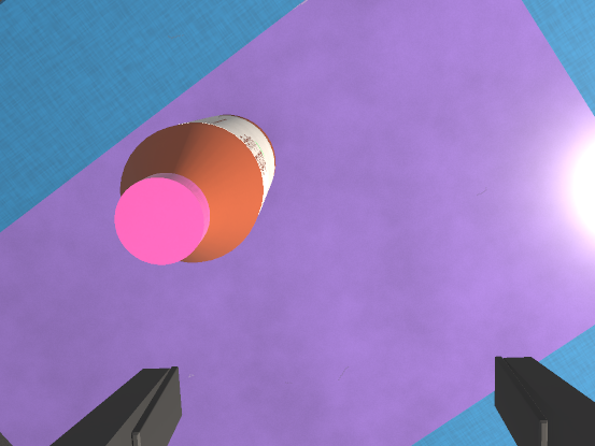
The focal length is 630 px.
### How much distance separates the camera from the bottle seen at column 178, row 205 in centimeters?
21.3

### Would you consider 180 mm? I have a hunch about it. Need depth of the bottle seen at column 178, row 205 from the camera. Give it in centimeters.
21.3

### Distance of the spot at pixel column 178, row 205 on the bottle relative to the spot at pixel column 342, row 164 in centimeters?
20.1

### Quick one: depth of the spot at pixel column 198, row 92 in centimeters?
39.2

